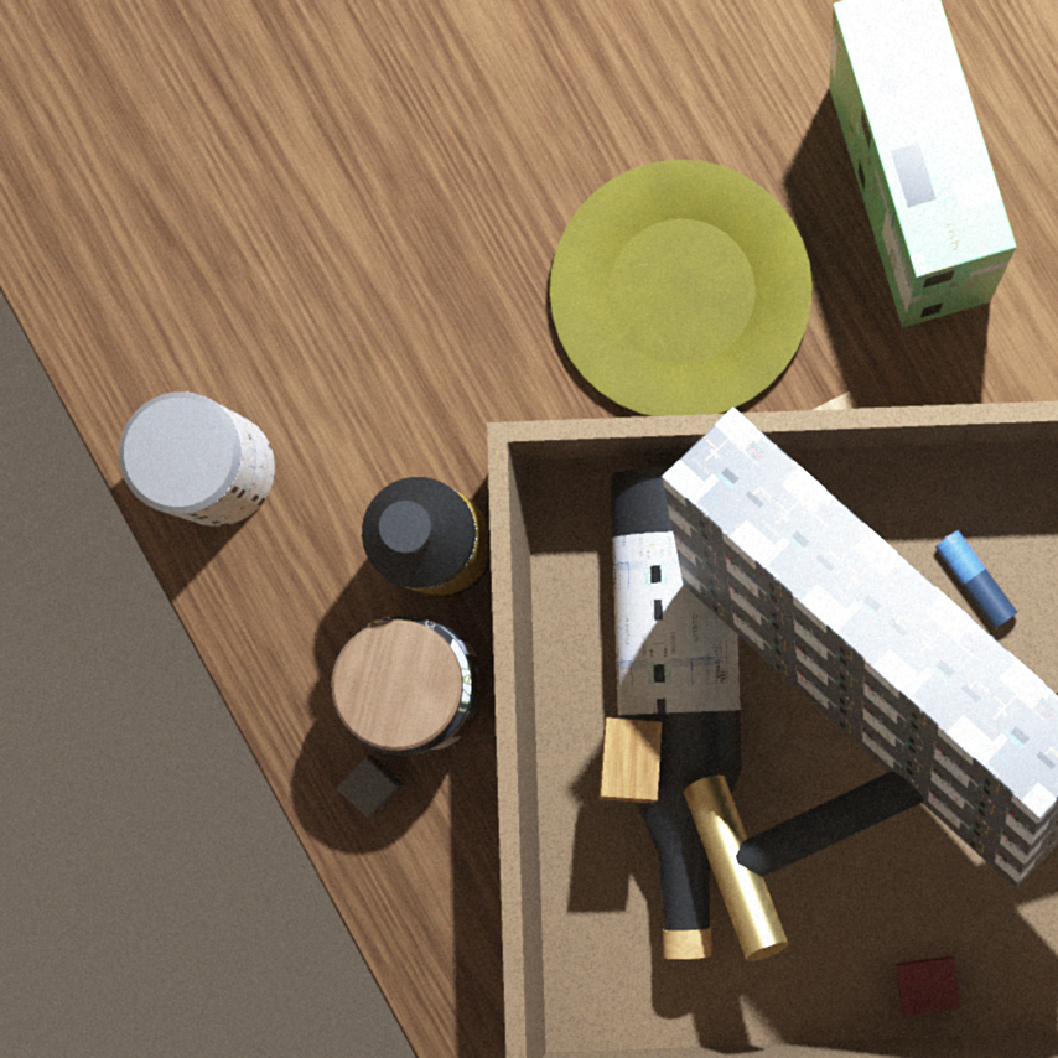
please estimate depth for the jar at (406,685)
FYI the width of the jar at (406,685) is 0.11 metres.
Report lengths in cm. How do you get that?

True span = 11.0 cm, as given
Endpoints: (331, 685), (483, 685)
Span in the image = 483 - 331 = 152 px
Focal length ≈ 2620 px
Distance = focal length * true span / span in the image = 2620 * 11.0 / 152 = 189.6 cm
